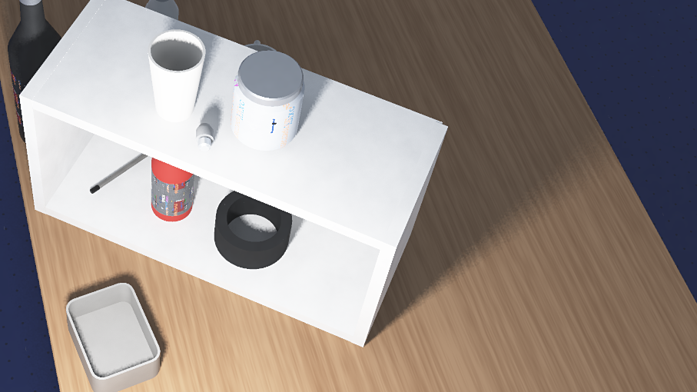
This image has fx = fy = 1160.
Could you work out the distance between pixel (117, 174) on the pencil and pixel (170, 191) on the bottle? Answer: 0.13 m.
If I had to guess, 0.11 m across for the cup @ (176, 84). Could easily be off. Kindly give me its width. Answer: 0.06 m.
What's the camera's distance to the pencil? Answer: 1.67 m.
